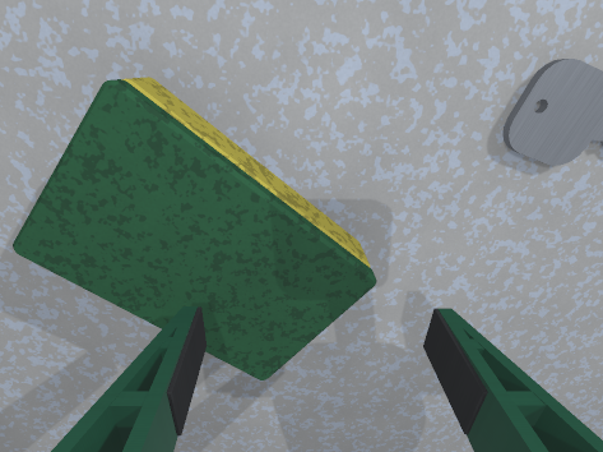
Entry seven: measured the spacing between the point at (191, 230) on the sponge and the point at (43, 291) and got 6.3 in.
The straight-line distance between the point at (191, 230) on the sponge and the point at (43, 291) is 6.3 in.
